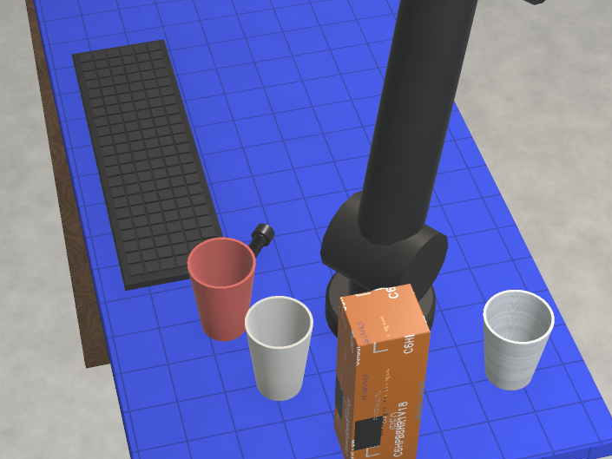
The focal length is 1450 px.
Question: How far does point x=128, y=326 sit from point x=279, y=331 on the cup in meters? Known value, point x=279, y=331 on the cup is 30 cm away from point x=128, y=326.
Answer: That's given as 0.3 m.

